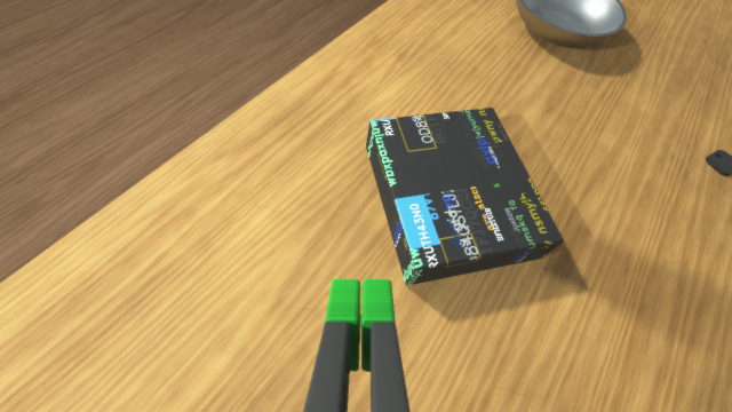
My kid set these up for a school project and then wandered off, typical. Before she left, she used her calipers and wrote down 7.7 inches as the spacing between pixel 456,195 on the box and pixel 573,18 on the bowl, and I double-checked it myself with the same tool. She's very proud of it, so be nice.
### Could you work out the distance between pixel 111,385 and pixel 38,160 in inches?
36.5 inches

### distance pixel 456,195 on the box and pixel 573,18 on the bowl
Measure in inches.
7.7 inches

